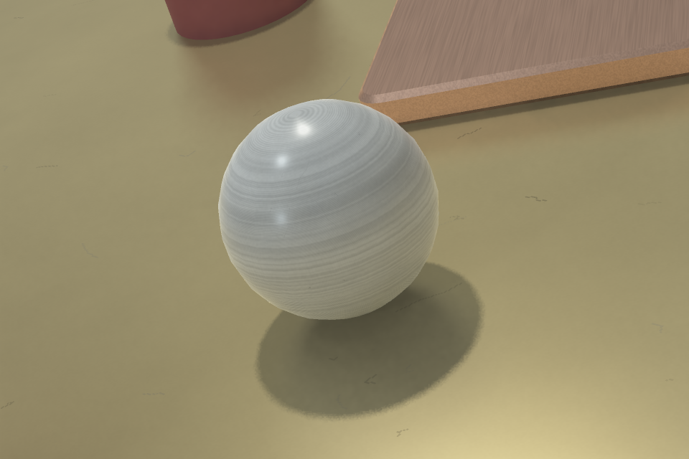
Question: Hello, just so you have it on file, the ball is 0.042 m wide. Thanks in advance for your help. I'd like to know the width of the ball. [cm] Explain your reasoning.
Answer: Actual size = 4.2 cm, as given
No estimate is needed, so the answer is 4.2 cm.
